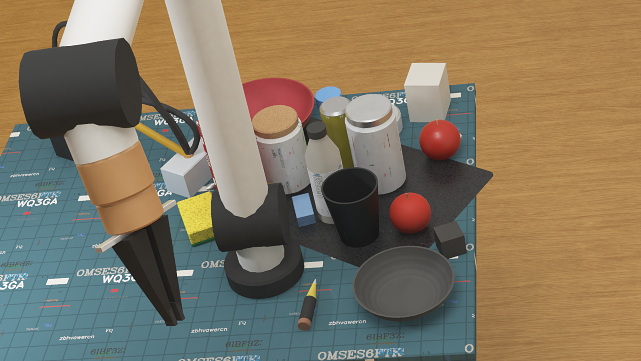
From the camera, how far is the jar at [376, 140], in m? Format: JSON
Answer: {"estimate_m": 2}
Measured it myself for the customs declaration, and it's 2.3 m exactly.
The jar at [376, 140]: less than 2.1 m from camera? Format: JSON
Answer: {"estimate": false}
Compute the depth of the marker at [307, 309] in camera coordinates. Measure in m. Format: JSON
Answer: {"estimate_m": 2.2}
